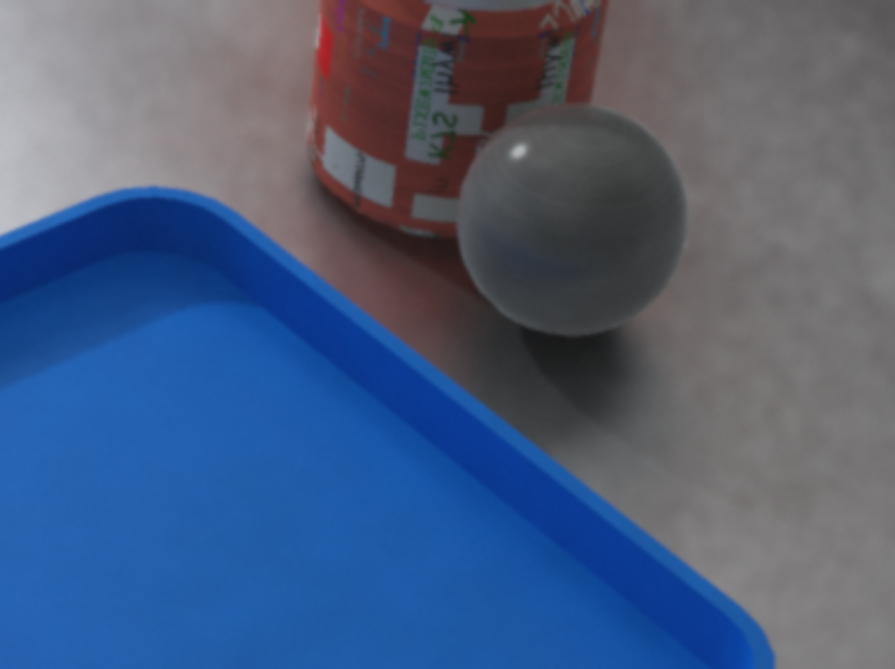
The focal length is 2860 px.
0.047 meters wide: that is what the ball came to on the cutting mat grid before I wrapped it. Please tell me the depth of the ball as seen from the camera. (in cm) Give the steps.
Real size = 4.7 cm, as given
Edges: (491, 300), (655, 135)
Apparent size = √((655 - 491)² + (300 - 135)²) = 233 px
Depth = focal length · real size / apparent size = 2860 · 4.7 / 233 = 57.7 cm
